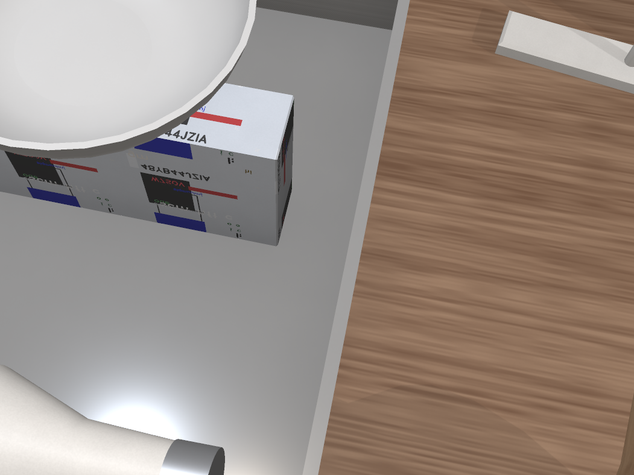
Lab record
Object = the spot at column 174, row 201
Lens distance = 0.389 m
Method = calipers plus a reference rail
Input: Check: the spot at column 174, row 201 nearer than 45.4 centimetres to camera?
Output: Yep
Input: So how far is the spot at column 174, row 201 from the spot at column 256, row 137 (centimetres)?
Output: 7.3 centimetres
